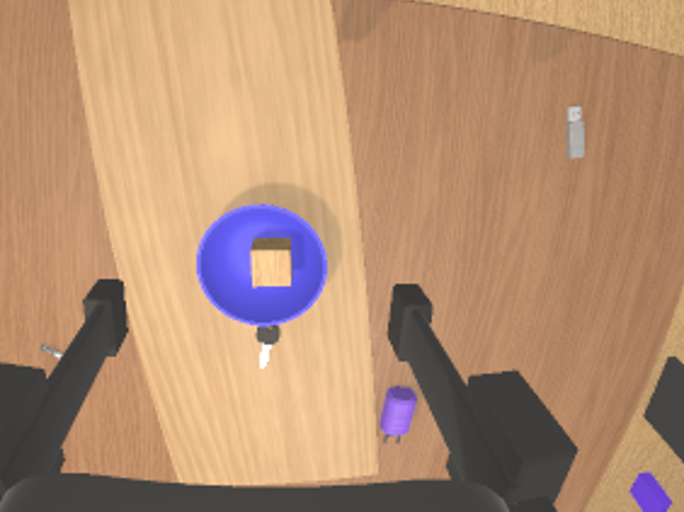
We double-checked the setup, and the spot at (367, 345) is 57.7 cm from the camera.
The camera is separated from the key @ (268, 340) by 56 cm.
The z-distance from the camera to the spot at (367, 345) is 57.7 cm.
